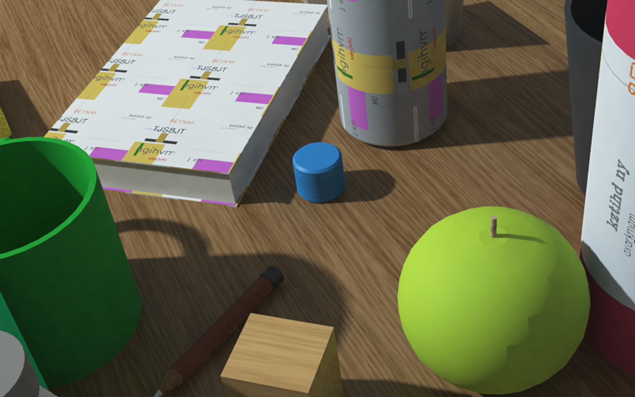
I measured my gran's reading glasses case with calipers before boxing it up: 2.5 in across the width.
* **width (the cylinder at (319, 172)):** 1.1 in
